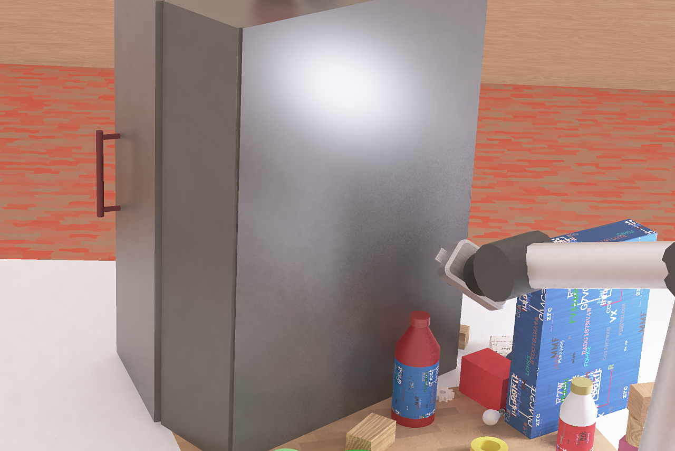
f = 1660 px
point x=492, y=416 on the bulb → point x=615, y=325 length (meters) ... 0.2
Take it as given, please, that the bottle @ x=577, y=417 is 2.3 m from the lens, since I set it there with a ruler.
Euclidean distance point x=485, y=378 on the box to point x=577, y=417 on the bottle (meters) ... 0.2
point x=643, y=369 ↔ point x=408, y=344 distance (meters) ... 0.5
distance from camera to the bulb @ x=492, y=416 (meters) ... 2.4
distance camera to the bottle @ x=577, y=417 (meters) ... 2.3
